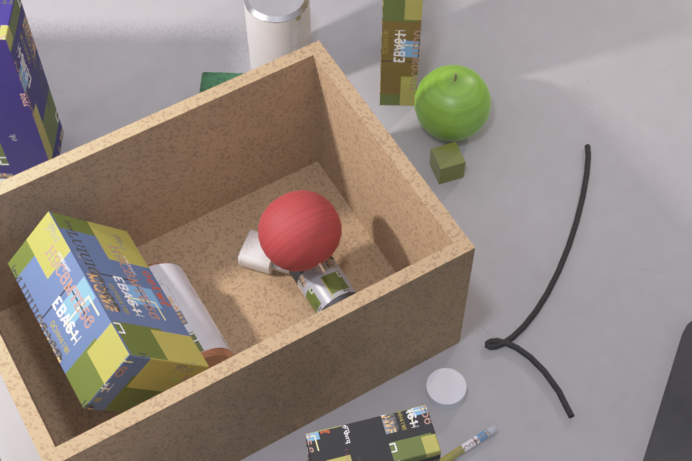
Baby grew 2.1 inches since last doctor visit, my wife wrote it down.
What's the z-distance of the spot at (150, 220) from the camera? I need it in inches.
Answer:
Approximately 46.6 inches.
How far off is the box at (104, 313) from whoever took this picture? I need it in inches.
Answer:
Approximately 38.6 inches.
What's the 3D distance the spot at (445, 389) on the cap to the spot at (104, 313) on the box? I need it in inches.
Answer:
Approximately 12.7 inches.
